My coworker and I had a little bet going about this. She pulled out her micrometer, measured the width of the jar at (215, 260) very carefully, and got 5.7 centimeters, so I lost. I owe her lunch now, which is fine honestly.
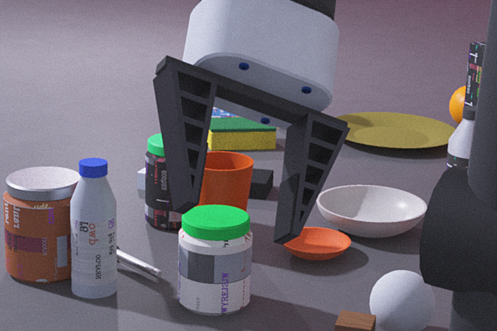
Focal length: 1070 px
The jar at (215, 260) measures 5.7 centimeters across.
